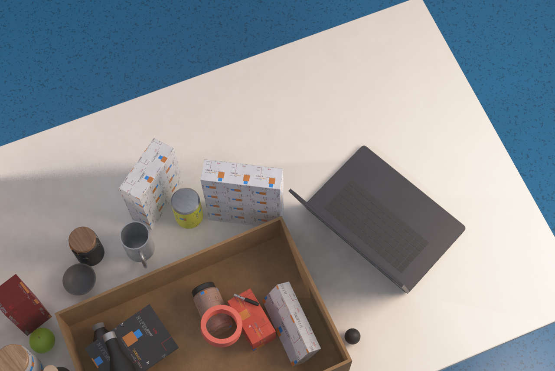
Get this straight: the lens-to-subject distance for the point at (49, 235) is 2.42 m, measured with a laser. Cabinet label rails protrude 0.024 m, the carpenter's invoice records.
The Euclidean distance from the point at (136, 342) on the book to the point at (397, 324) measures 0.65 m.
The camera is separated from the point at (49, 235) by 2.42 m.
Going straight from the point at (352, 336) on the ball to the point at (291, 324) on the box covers 0.16 m.
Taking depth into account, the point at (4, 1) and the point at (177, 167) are 1.44 m apart.
